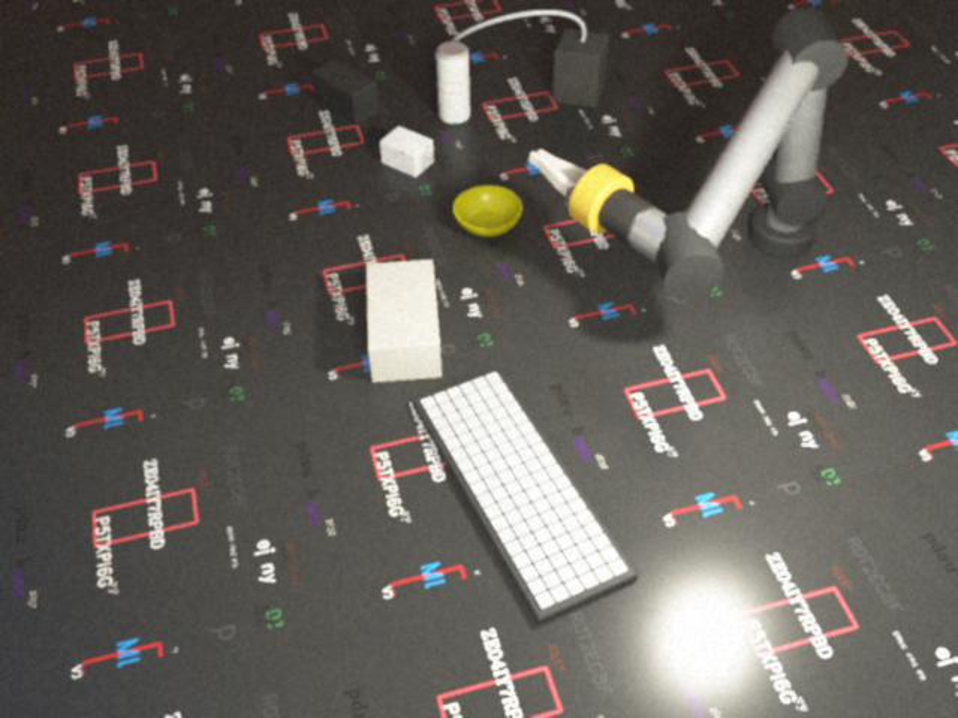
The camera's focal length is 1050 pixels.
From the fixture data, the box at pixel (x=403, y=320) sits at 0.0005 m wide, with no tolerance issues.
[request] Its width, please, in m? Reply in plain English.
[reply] Roughly 0.1 m. The 0.0005 m figure must have the wrong number or unit.
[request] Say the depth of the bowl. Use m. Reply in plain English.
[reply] Looks like 1.7 m.
